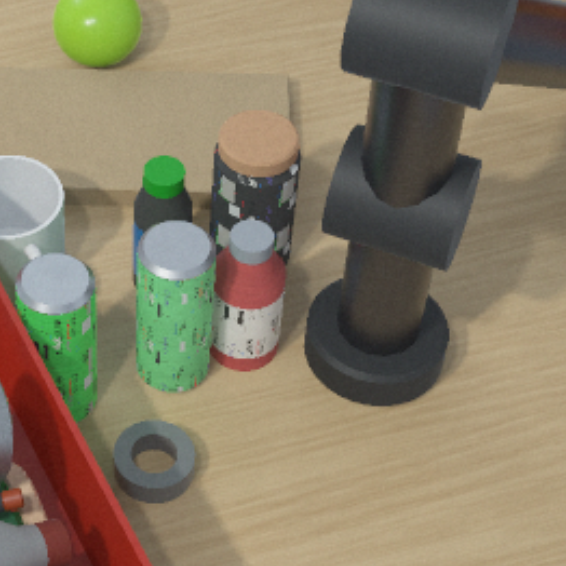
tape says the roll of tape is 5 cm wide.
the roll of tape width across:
5 cm.
